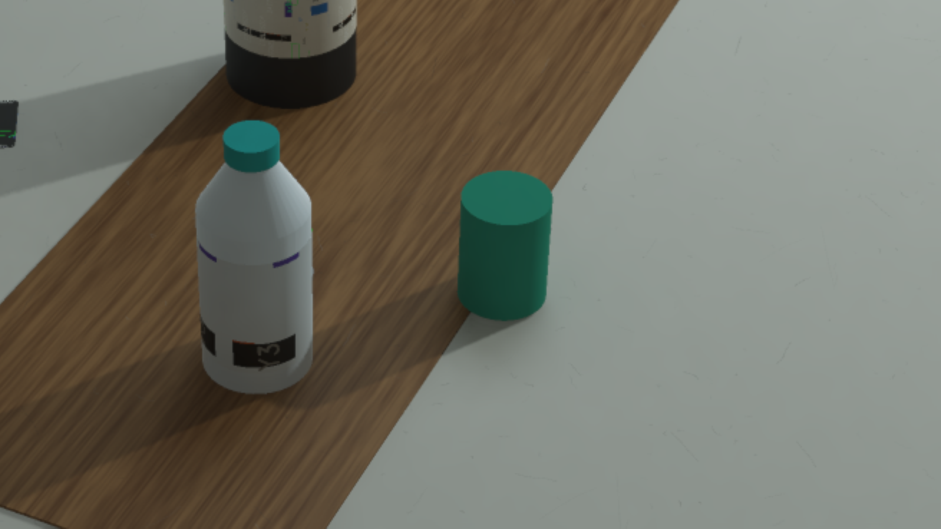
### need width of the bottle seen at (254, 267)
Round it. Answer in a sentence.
I'd say 6 cm.

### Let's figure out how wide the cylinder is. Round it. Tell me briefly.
About 5 cm.

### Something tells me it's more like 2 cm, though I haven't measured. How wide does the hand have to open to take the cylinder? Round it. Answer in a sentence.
My estimate is 5 cm.

